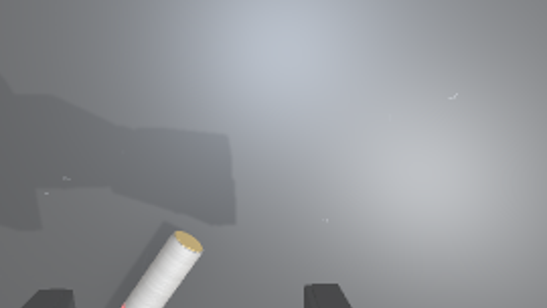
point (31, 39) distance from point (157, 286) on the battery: 102 millimetres
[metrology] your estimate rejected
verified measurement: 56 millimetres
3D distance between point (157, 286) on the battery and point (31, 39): 56 millimetres
